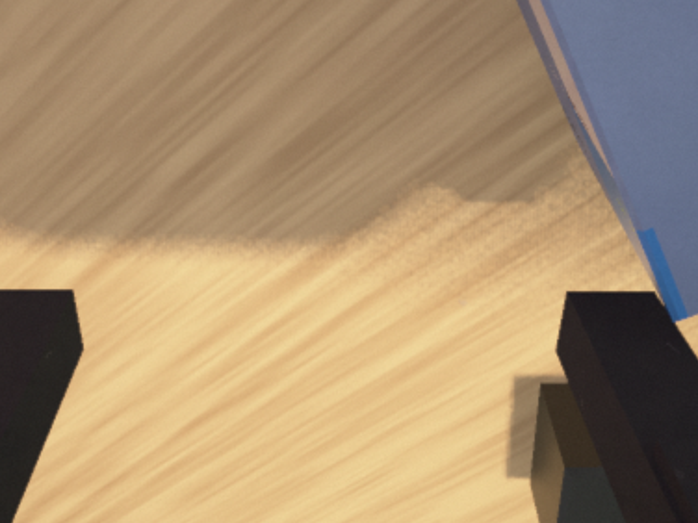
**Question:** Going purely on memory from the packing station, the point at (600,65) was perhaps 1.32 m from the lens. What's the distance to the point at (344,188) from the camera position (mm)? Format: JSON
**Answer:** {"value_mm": 155}

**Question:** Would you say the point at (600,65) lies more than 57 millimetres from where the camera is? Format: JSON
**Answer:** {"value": true}

